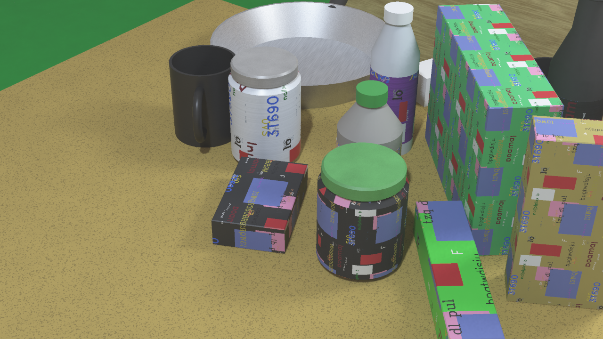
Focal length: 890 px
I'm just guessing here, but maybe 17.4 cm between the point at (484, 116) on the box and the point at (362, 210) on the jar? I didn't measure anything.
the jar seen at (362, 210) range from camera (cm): 77.4
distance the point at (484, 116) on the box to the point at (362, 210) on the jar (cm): 13.5
